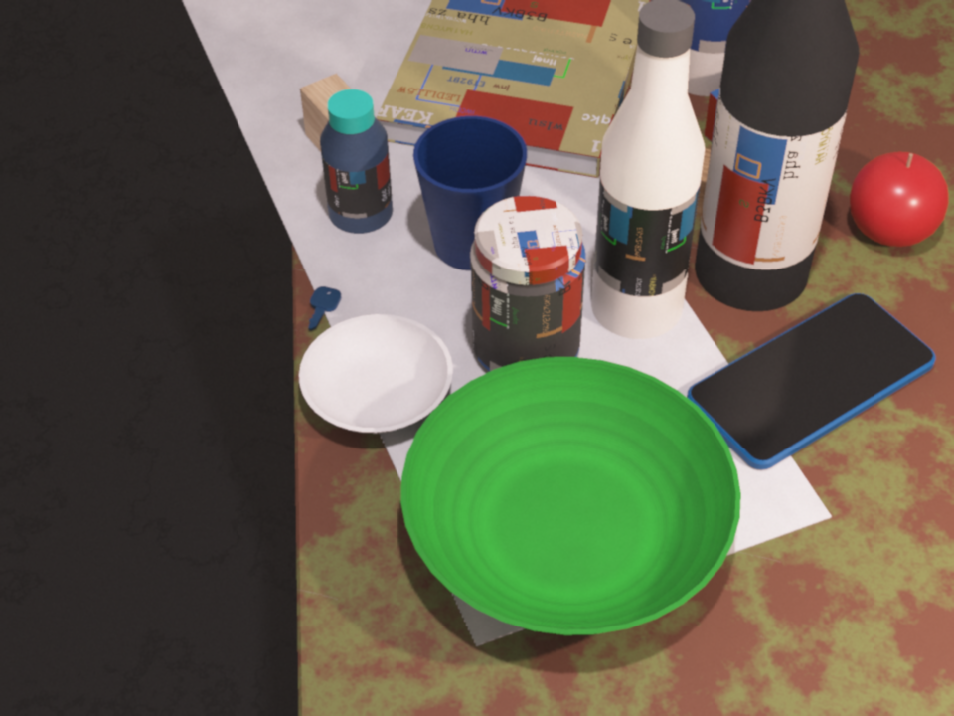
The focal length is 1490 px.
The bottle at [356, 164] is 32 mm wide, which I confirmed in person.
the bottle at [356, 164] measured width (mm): 32
